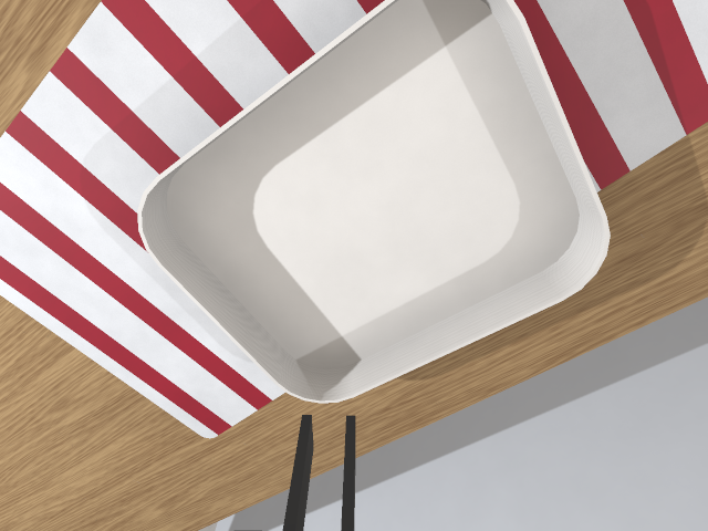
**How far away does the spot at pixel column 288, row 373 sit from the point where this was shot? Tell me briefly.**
Measured from the camera, the spot at pixel column 288, row 373 is 33.9 centimetres away.

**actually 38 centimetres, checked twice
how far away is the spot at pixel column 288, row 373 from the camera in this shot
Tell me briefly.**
The spot at pixel column 288, row 373 is at a depth of 38 centimetres.

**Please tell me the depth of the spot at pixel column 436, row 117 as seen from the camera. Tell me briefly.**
Along the camera's viewing axis, the spot at pixel column 436, row 117 is 29.2 centimetres out.

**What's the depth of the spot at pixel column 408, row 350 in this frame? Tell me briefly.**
The z-distance from the camera to the spot at pixel column 408, row 350 is 36.8 centimetres.

